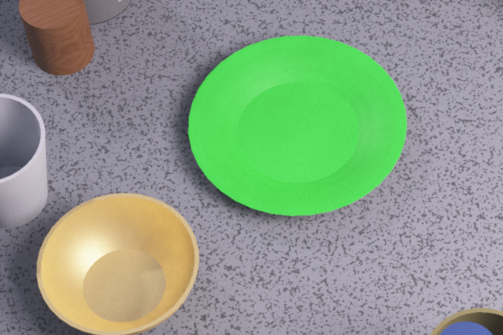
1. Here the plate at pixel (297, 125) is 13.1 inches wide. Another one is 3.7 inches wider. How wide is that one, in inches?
16.8 inches
